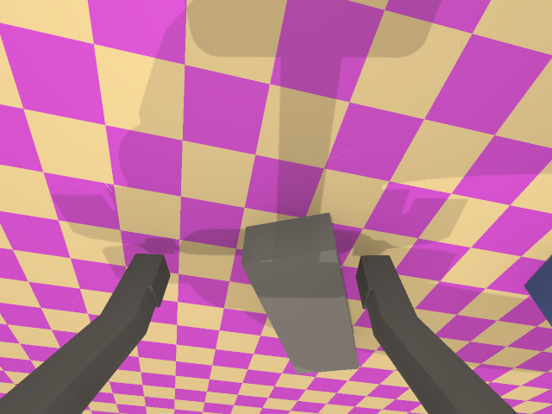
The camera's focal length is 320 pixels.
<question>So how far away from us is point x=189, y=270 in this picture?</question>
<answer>13.4 centimeters</answer>
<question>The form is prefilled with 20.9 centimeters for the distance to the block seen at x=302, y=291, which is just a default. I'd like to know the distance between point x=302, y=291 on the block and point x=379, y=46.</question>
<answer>7.9 centimeters</answer>
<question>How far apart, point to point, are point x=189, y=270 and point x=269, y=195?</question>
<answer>5.3 centimeters</answer>
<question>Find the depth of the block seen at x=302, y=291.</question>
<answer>11.2 centimeters</answer>
